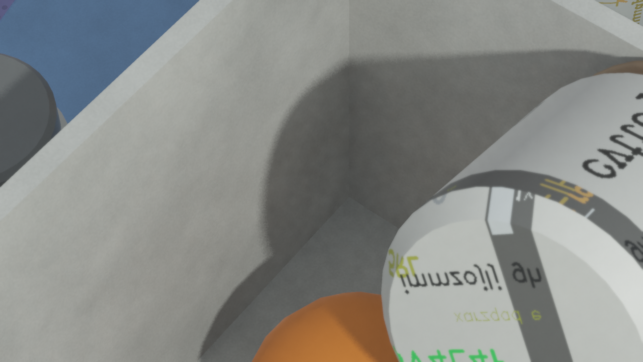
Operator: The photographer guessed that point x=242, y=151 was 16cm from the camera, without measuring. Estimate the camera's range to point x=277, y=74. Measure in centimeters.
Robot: 55.7cm.
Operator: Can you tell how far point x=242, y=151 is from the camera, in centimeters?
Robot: 56.6cm.
